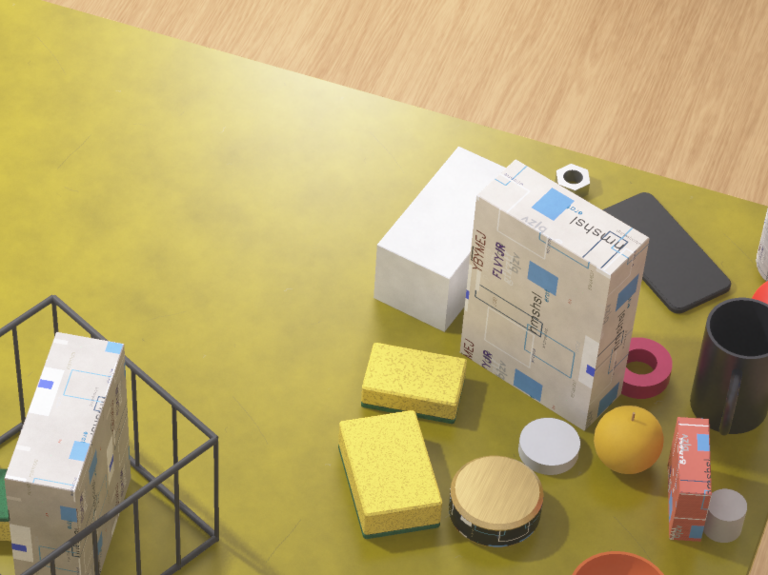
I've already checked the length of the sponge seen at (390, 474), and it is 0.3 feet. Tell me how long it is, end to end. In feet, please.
0.3 feet
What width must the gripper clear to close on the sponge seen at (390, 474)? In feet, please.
0.2 feet
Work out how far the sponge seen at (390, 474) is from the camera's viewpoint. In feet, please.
6.2 feet
